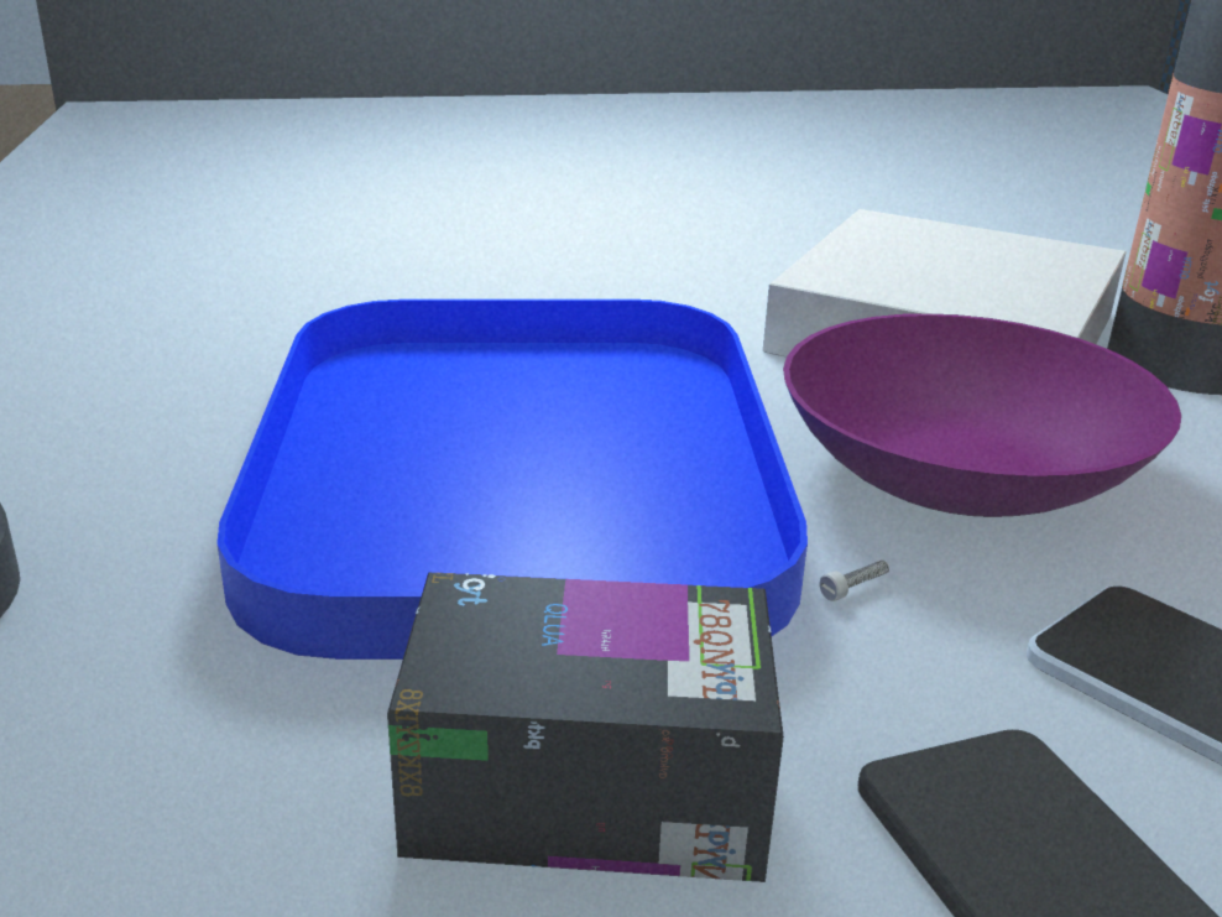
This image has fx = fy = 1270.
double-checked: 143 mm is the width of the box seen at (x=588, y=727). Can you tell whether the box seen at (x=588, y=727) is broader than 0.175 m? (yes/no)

no

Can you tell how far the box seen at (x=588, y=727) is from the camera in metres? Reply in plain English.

The camera is 0.461 m from the box seen at (x=588, y=727).

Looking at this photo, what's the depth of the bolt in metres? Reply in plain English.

The depth is 0.65 m.

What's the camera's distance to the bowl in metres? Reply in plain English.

That's 0.824 m.

